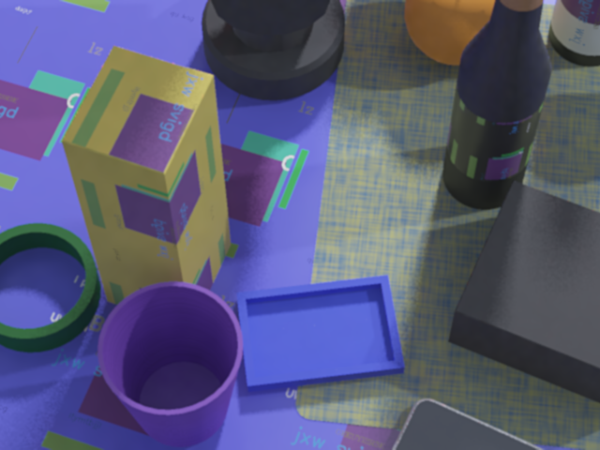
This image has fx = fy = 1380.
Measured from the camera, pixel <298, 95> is 106 cm away.
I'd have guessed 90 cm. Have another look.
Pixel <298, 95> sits 106 cm from the camera.
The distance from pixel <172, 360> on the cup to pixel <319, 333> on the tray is 10 cm.
